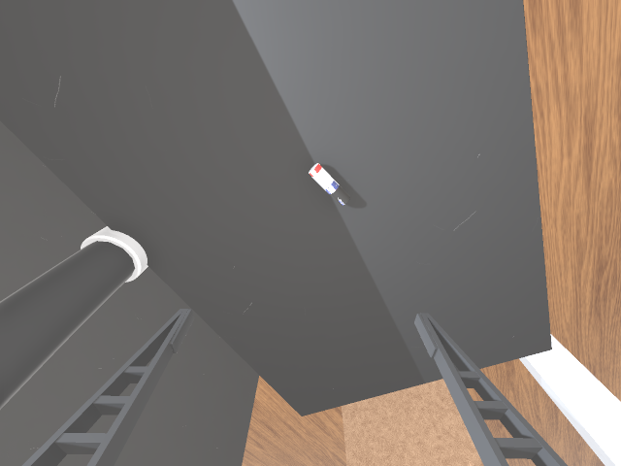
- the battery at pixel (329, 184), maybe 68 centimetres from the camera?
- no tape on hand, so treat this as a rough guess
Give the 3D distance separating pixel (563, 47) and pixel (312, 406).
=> 138.1 centimetres
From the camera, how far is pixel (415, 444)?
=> 87.6 centimetres
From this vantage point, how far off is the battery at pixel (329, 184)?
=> 32.2 centimetres
